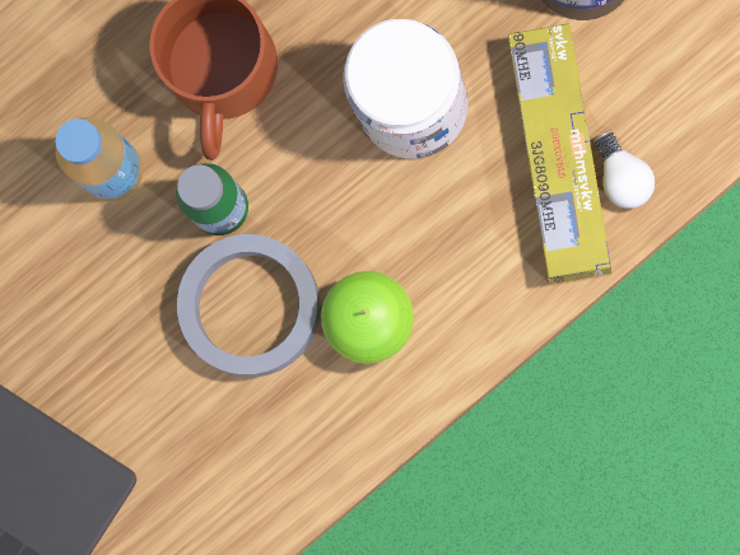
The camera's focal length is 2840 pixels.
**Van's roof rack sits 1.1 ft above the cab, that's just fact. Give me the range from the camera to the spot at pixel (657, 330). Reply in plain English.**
The spot at pixel (657, 330) sits about 9.4 ft away.

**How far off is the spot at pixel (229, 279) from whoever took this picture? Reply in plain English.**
It's about 6.8 ft away.

